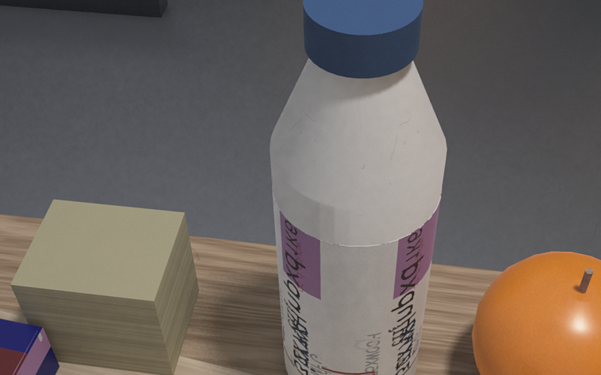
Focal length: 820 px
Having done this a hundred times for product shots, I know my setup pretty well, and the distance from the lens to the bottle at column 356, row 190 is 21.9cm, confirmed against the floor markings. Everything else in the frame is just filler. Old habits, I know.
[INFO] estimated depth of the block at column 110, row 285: 28.4cm.
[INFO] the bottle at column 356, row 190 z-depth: 21.9cm.
